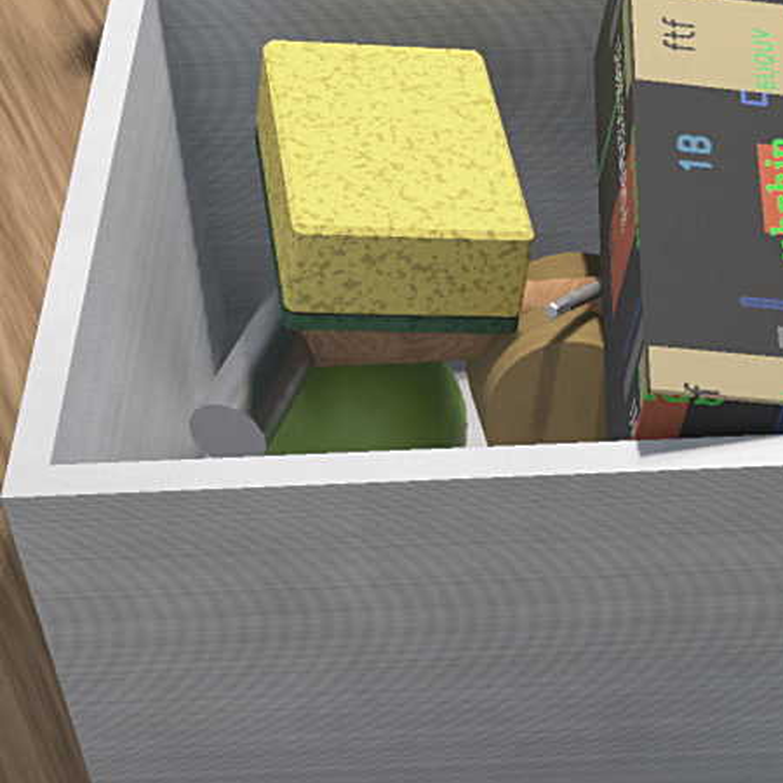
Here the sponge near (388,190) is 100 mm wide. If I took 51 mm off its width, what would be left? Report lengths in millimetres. 49 mm
